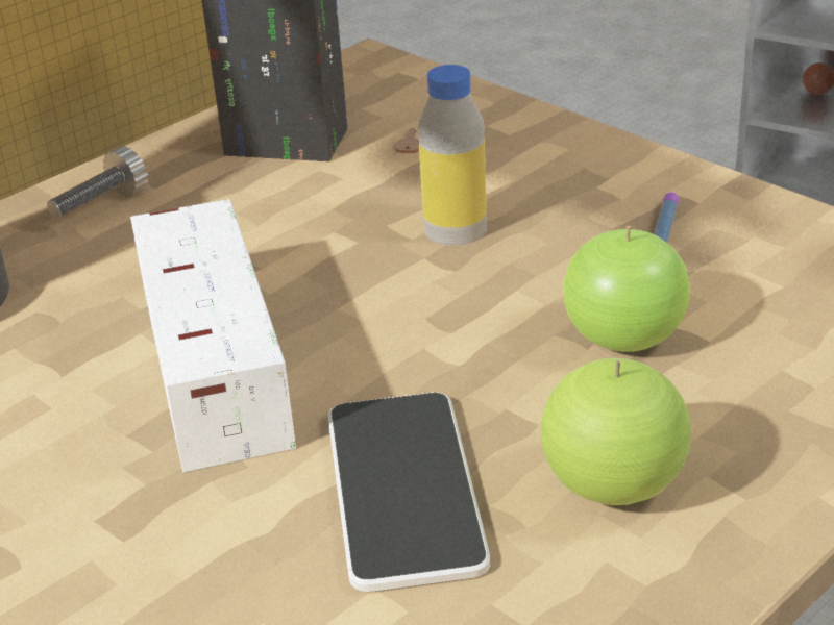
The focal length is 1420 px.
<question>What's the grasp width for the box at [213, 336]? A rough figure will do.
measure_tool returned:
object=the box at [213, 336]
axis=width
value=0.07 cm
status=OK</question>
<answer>I think there's been a mix-up: it looks like 0.07 metres, not 0.07 cm.</answer>
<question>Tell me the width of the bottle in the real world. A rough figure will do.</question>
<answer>roughly 0.05 metres</answer>
